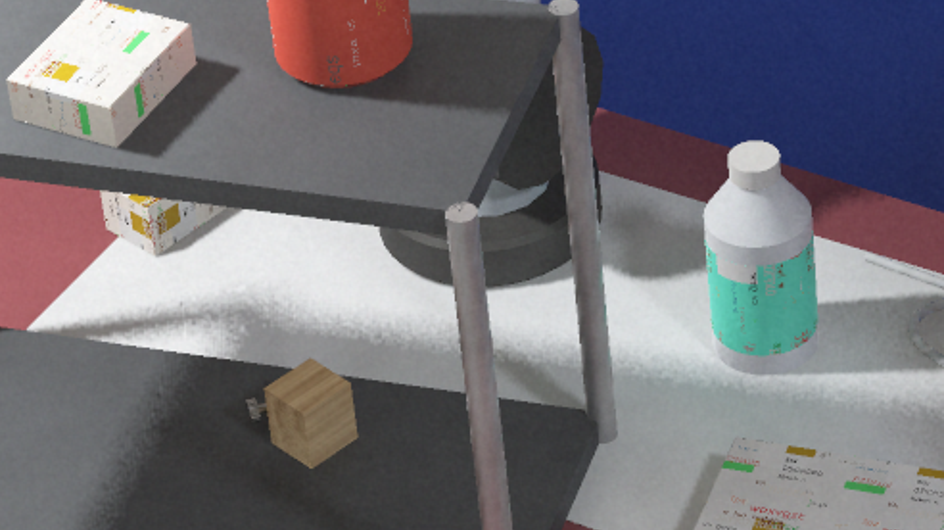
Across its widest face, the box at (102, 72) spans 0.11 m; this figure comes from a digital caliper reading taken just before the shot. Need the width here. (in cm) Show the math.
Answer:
True size ≈ 11.0 cm (given)
There's nothing to calculate: the width is 11.0 cm.
